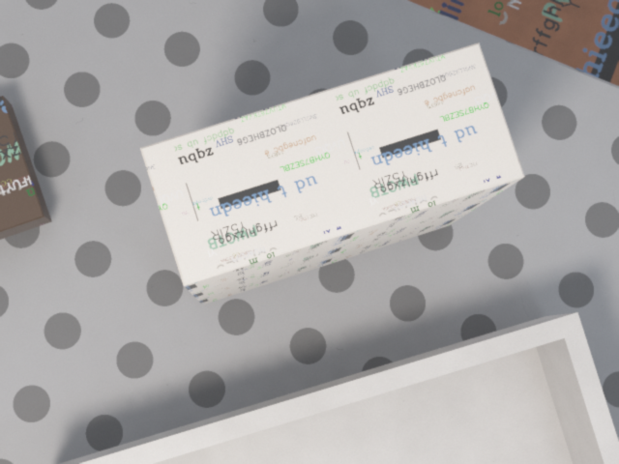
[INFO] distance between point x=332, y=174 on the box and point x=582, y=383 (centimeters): 21.4
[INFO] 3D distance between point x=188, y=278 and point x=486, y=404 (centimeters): 26.9
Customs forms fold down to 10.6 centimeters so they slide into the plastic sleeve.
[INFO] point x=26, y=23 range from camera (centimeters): 73.6
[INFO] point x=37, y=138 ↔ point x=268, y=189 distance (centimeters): 25.2
